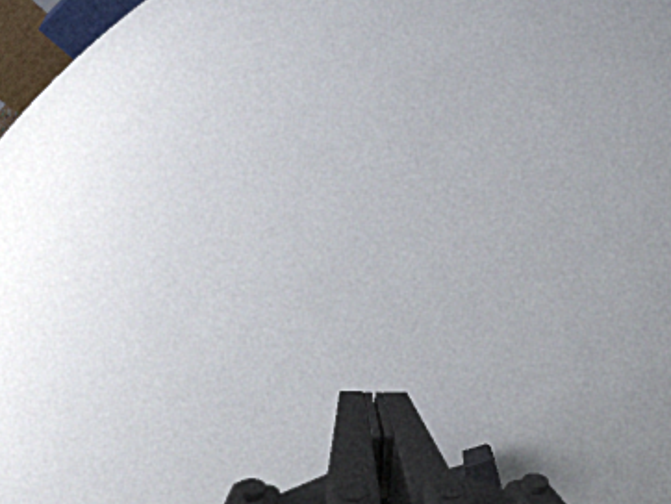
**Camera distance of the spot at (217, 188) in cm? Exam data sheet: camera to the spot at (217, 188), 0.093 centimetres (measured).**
It looks closer to 23.9 centimetres, so I'd double-check that 0.093 centimetres.

